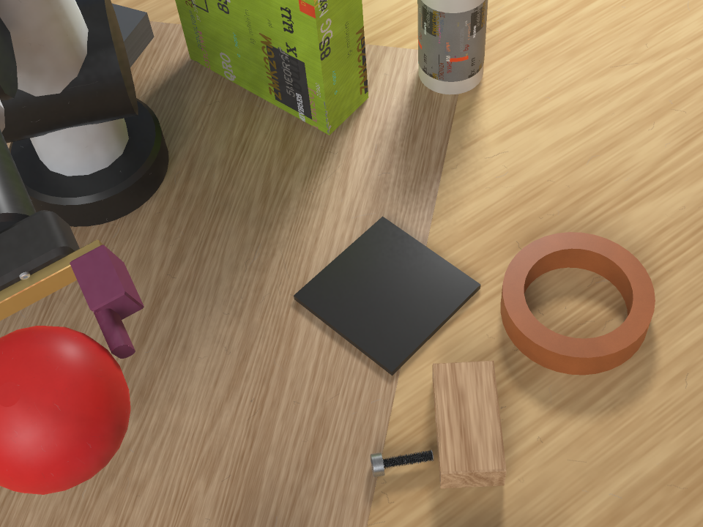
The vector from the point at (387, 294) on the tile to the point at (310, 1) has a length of 21.8cm.
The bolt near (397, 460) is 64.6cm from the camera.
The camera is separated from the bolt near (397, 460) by 64.6cm.
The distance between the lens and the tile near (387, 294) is 72.7cm.
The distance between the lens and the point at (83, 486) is 66.1cm.
